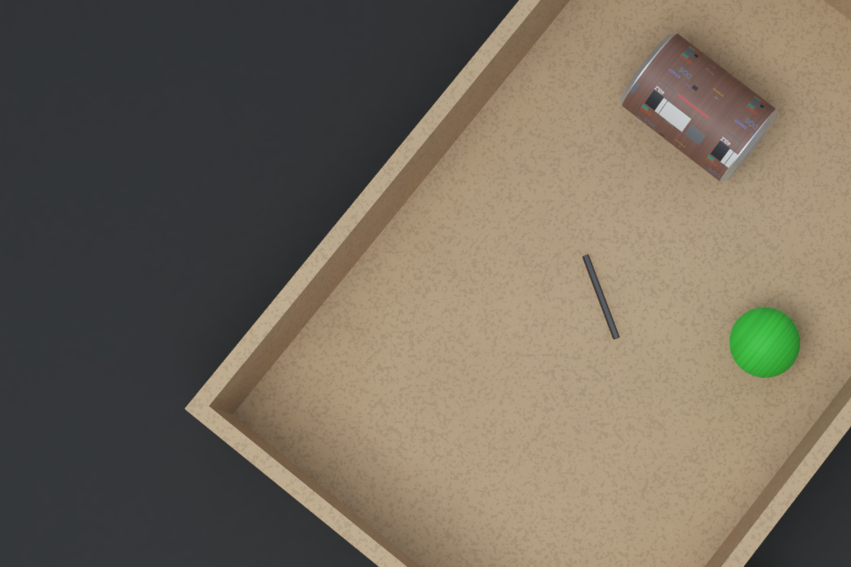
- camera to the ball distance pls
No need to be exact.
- Along the camera's viewing axis, the ball is 1.5 m out.
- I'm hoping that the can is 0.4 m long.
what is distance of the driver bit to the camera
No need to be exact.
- The depth of the driver bit is 1.6 m.
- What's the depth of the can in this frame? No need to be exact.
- Relative to the camera, the can sits at a depth of 1.5 m.
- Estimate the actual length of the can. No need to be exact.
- The overall length of the can works out to 0.1 m.
